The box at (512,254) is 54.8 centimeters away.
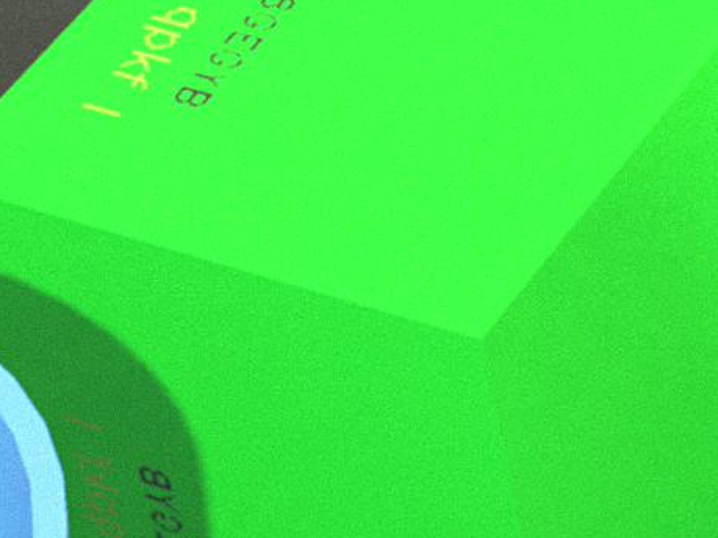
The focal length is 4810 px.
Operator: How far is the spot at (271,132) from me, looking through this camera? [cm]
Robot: 57.2
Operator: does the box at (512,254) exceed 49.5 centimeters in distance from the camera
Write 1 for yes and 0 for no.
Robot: 1
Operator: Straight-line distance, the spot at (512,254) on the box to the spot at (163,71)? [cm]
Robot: 5.9
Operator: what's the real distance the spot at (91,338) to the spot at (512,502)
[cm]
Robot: 5.9
